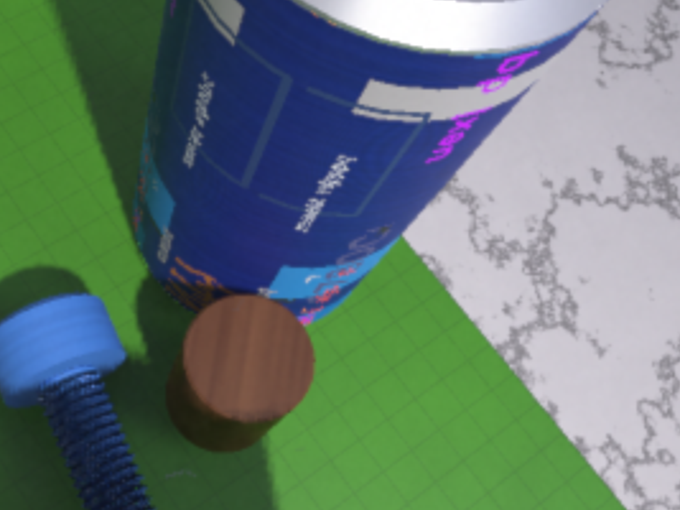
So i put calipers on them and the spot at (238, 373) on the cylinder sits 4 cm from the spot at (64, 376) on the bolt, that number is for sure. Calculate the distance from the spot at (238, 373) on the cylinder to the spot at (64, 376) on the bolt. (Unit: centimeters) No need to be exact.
4 cm
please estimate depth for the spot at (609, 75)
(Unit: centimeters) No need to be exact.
around 137 cm
